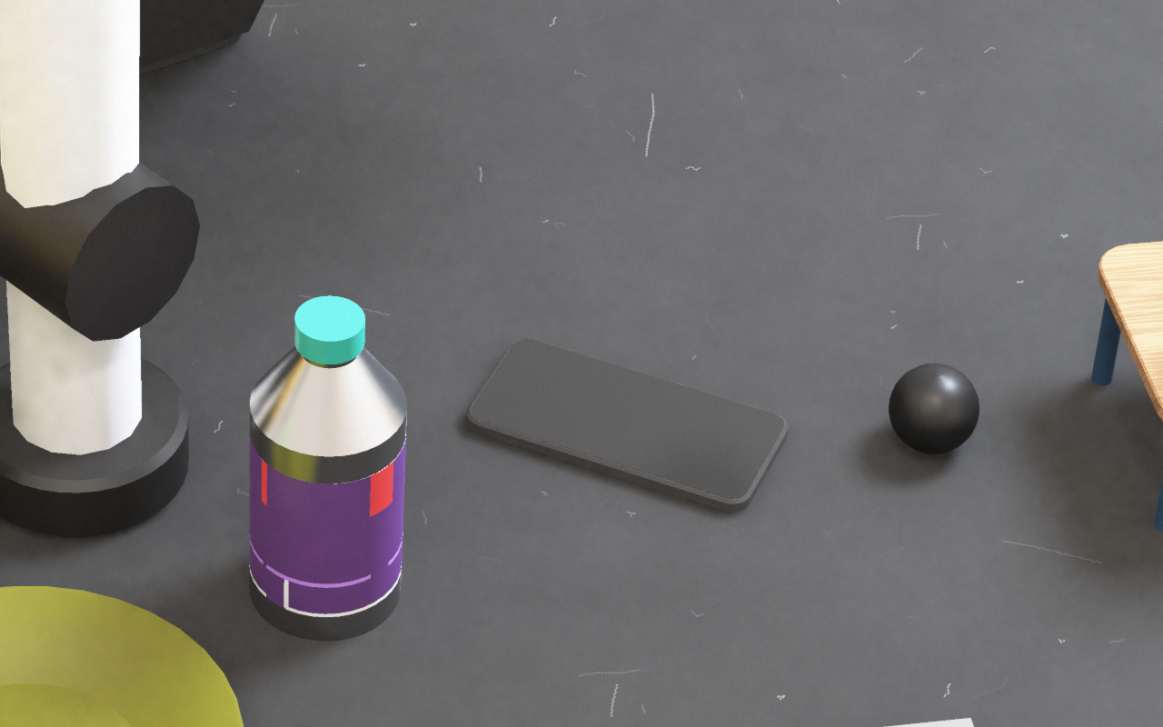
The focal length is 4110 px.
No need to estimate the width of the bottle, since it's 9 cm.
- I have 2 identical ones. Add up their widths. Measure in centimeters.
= 18
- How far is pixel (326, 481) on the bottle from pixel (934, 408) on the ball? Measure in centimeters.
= 42
